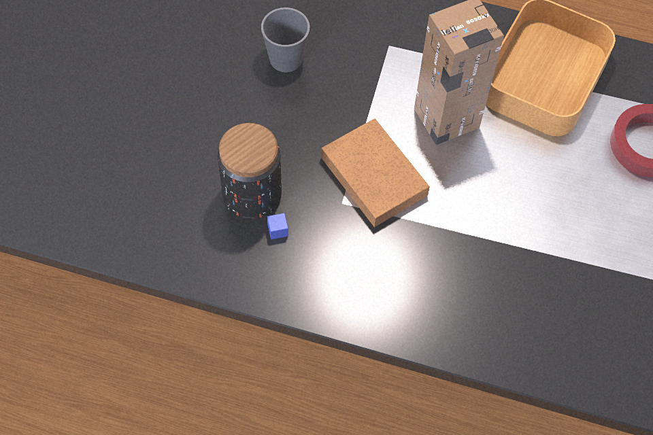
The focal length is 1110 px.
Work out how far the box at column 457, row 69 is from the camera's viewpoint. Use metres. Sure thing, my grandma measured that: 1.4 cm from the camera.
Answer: I think there's been a mix-up: it looks like 1.41 meters, not 1.4 cm.
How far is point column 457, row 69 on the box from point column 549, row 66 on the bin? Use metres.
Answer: about 0.27 meters
